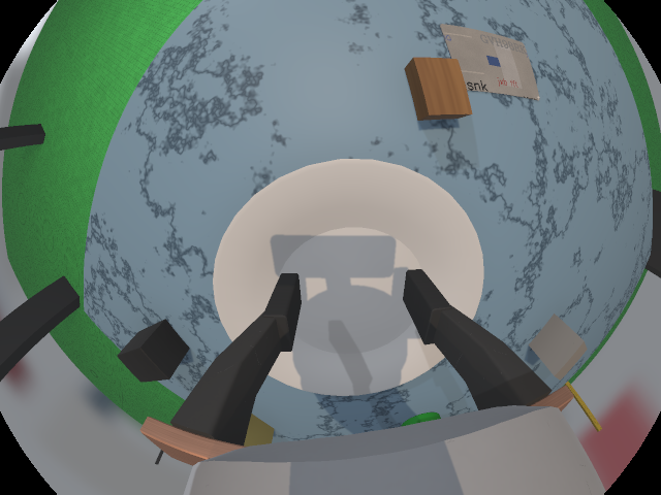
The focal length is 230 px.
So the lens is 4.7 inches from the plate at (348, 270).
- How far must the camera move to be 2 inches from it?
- 2.7 inches.
